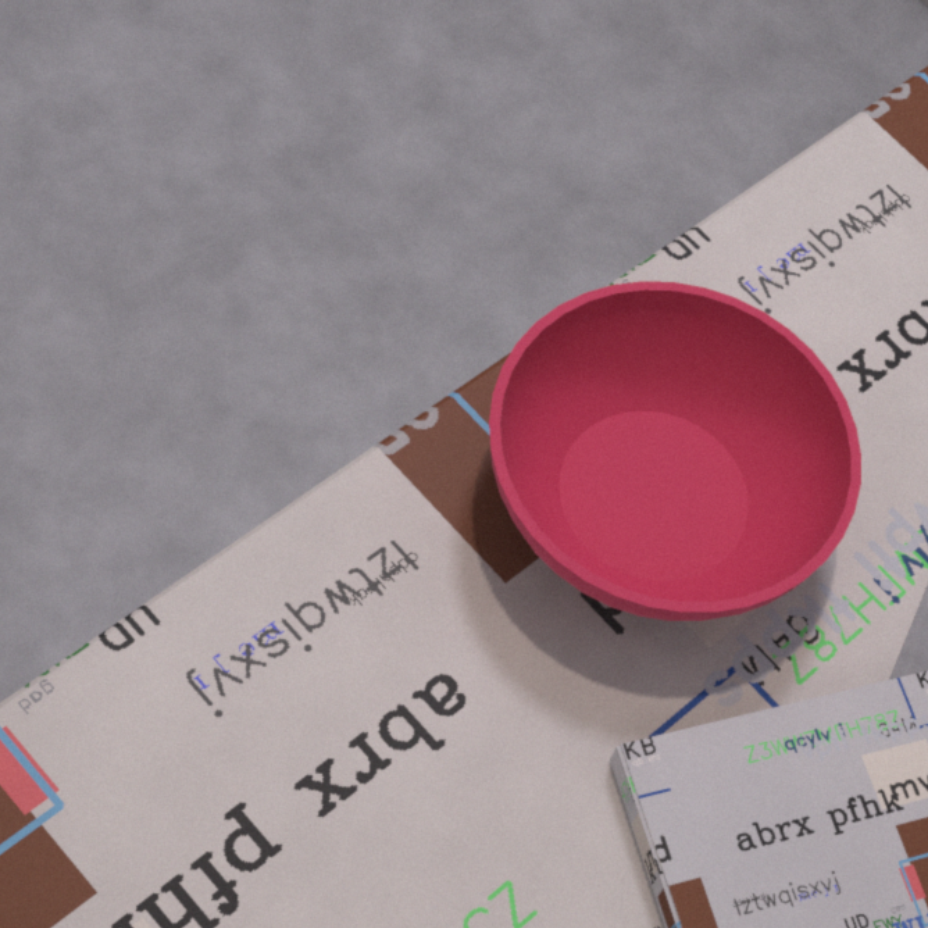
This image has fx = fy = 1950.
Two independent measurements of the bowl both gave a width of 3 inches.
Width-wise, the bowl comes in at 3 inches.
